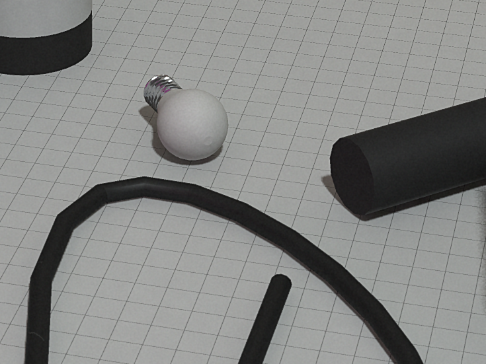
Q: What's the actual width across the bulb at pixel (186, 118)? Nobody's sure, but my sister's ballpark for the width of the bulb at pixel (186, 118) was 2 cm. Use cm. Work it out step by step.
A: Depth ≈ 64.7 cm
Opposite edges: (168, 151), (194, 89)
Span in the image = sqrt((194 - 168)^2 + (151 - 89)^2) = 67 px
Focal length ≈ 2010 px
Actual span = depth * span in the image / focal length = 64.7 * 67 / 2010 = 2.2 cm
